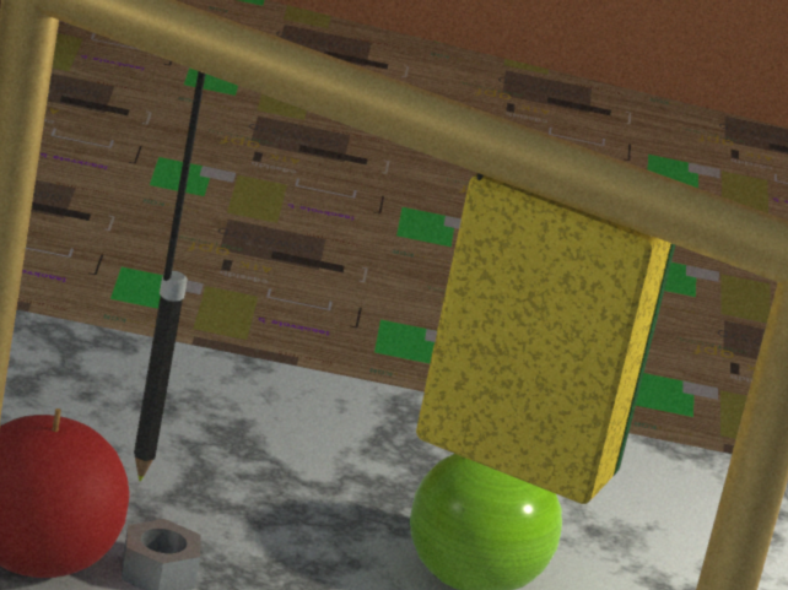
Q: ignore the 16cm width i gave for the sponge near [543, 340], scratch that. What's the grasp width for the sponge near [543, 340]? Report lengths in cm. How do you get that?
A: Depth ≈ 125.3 cm
Edge pixels: (440, 316), (644, 367)
Apparent size = √((644 − 440)² + (367 − 316)²) = 210 px
Focal length ≈ 3520 px
Physical size = depth × apparent size ÷ focal length = 125.3 × 210 ÷ 3520 = 7.5 cm
